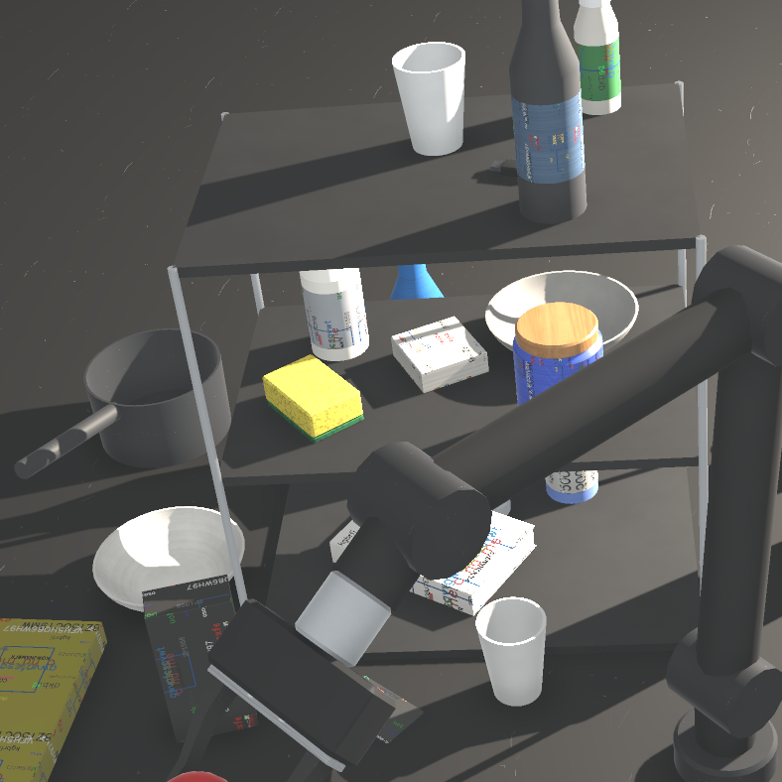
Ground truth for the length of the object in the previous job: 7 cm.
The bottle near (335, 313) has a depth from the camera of 177 cm.
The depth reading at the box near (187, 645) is 165 cm.
